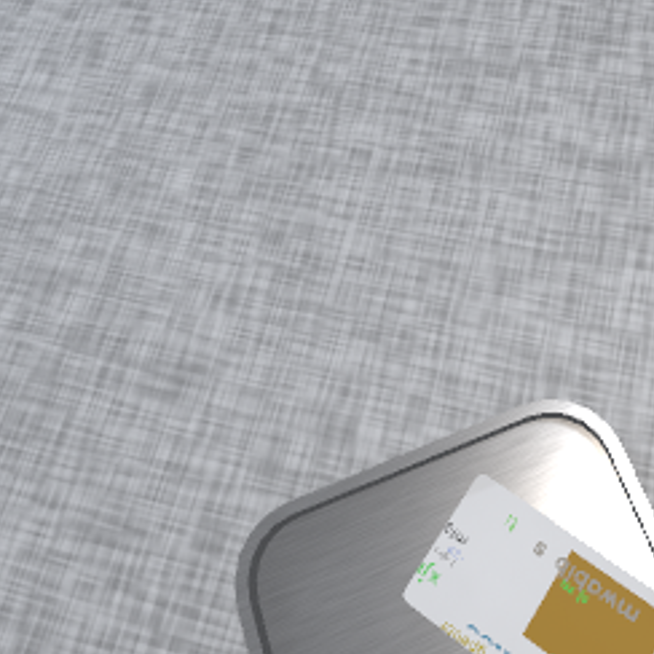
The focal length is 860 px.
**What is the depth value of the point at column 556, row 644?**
0.314 m

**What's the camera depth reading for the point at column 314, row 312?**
0.377 m

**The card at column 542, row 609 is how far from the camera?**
0.319 m

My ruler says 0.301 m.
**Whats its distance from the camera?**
0.301 m

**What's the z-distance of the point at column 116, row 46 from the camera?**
0.421 m

